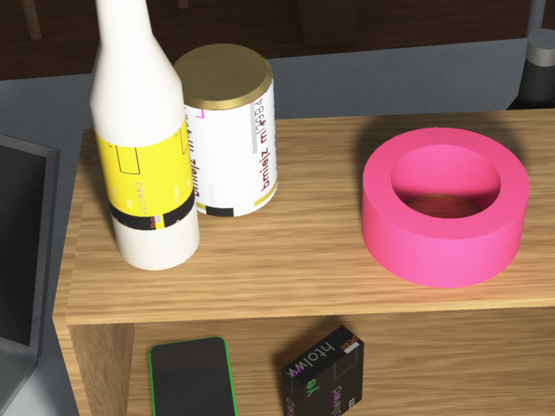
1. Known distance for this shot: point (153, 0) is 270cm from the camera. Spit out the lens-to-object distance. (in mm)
2700 mm
